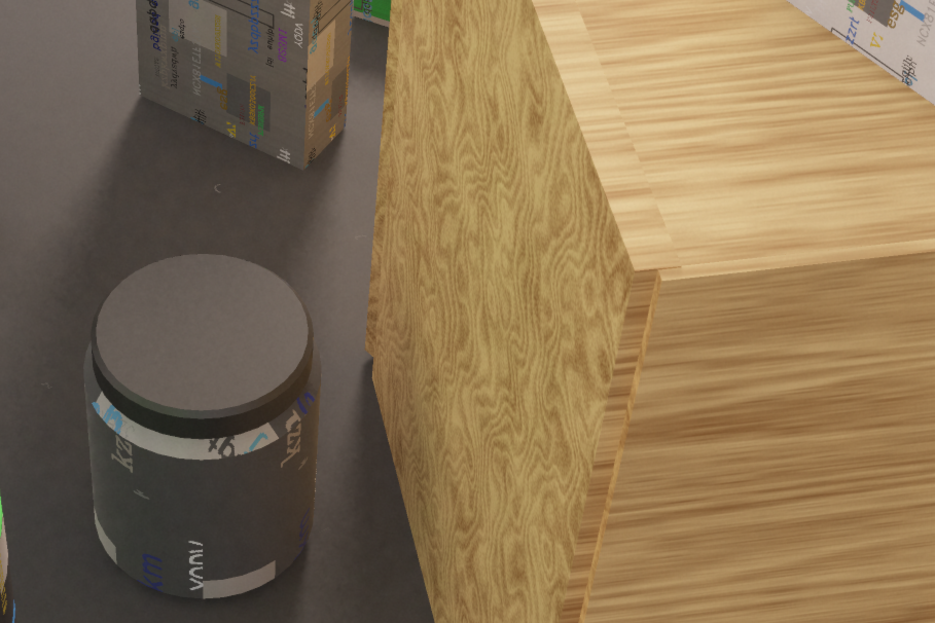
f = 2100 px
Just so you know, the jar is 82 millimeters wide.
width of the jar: 82 millimeters
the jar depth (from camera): 718 millimeters
